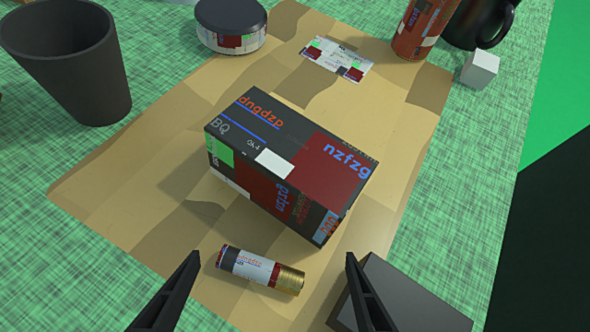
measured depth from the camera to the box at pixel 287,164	21.3 cm
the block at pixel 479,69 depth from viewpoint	37.9 cm
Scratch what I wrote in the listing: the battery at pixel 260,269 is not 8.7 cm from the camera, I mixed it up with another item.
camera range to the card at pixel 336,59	38.7 cm
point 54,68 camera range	21.4 cm
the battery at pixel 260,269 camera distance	21.8 cm
